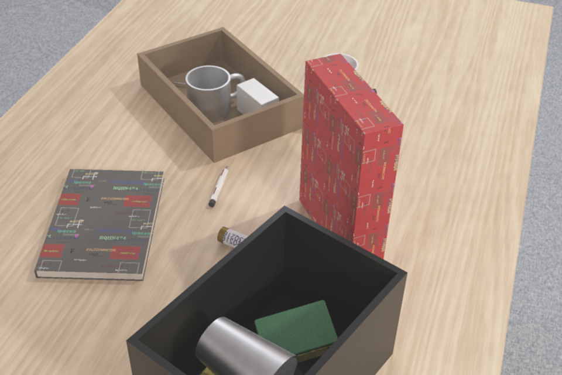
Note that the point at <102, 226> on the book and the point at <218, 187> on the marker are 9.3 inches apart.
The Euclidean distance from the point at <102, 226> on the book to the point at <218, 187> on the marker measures 9.3 inches.
